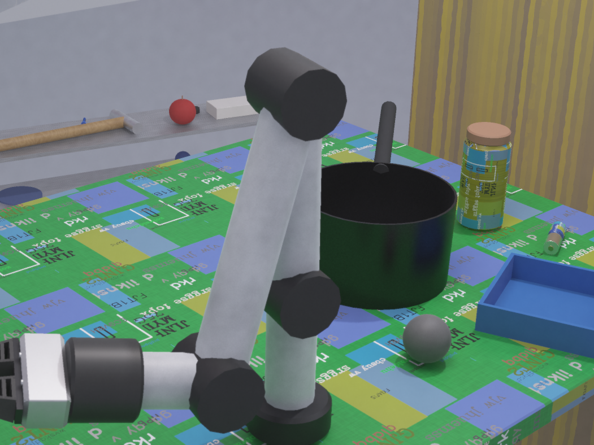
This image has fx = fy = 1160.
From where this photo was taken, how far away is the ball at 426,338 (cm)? That's 126.5 cm.
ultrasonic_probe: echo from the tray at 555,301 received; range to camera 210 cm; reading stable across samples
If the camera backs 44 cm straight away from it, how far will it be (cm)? It works out to 254 cm.
